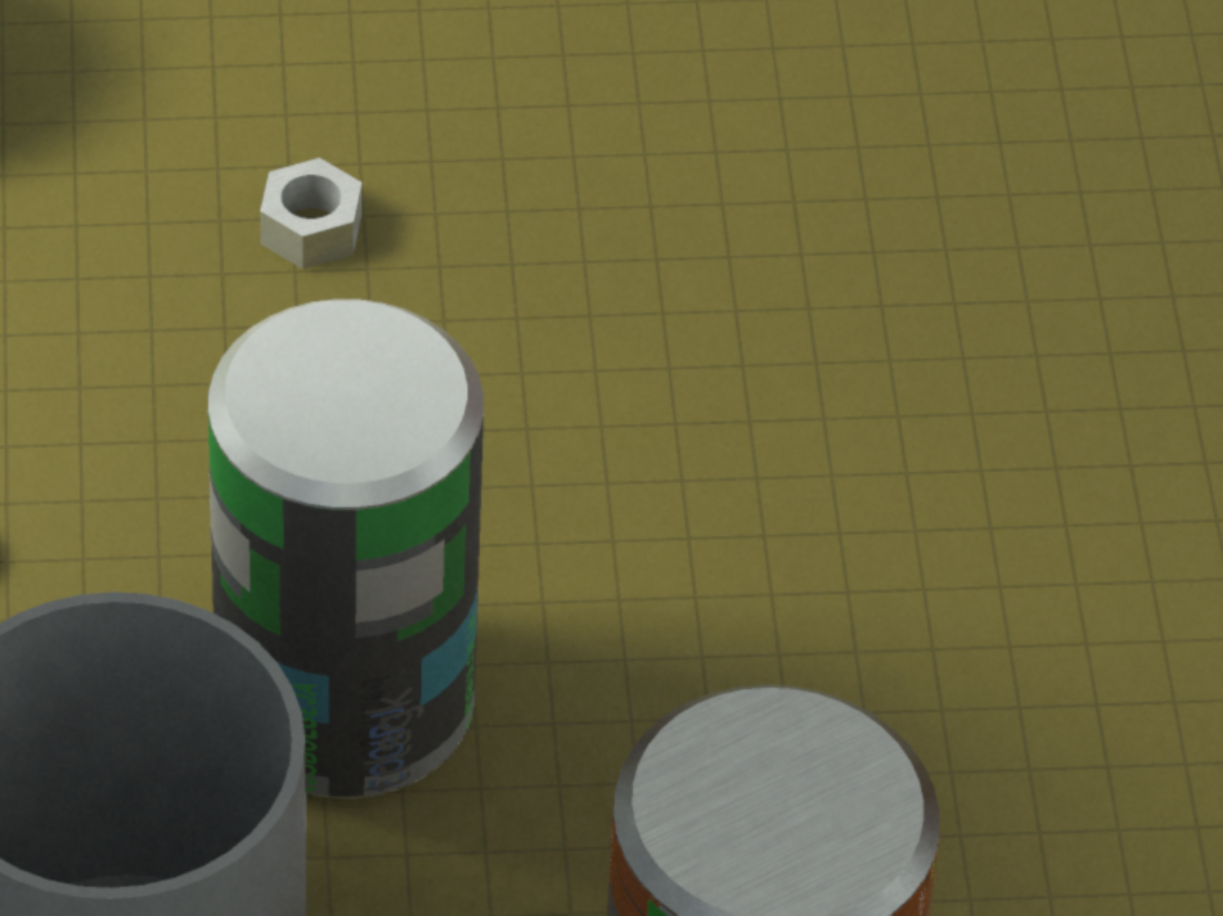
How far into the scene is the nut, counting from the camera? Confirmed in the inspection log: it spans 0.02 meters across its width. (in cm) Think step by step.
True span ≈ 2.0 cm (given)
Edges: (261, 213), (360, 213)
Span in the image = 360 - 261 = 99 px
Focal length ≈ 5570 px
Distance from the camera = focal length · true span / span in the image = 5570 · 2.0 / 99 = 112.5 cm
